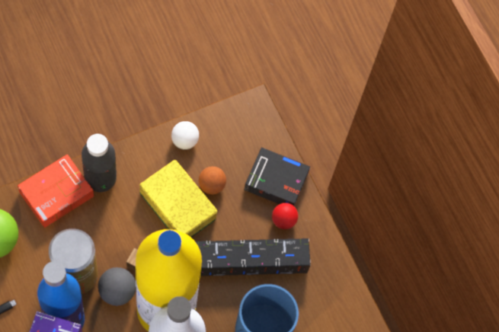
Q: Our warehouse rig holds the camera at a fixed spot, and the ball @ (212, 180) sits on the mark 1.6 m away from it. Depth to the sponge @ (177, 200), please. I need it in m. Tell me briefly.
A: The sponge @ (177, 200) sits 1.6 m from the camera.
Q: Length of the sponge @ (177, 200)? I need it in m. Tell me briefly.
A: The longest visible dimension of the sponge @ (177, 200) is 0.09 m.
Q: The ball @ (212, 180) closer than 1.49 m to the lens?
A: No.
